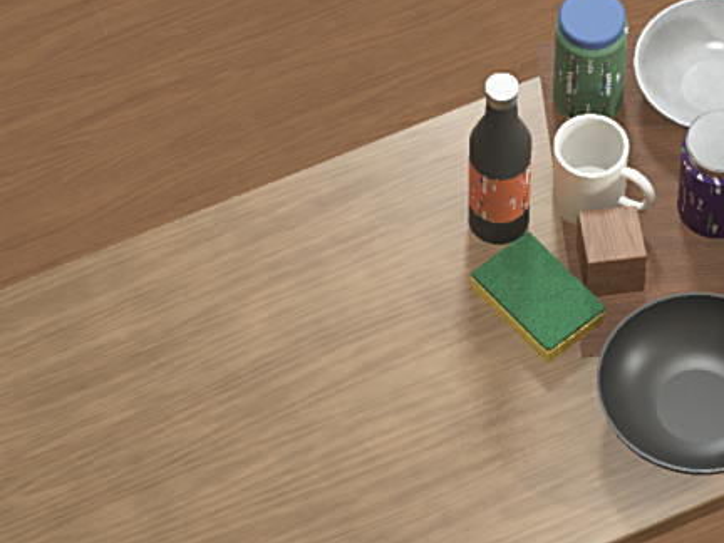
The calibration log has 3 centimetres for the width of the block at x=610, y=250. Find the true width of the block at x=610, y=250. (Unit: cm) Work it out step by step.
Actual size ~ 3.0 cm (given)
No estimate is needed, so the answer is 3.0 cm.
